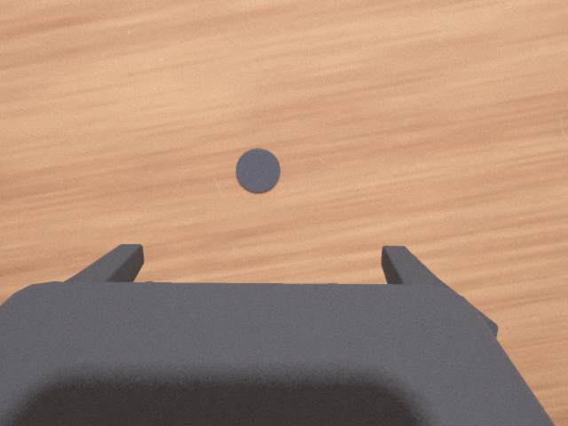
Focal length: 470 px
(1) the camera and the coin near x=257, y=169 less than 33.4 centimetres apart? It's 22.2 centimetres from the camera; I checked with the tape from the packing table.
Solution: Yes.
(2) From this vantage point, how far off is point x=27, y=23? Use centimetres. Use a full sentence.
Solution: The distance from the camera to point x=27, y=23 is 19.9 centimetres.
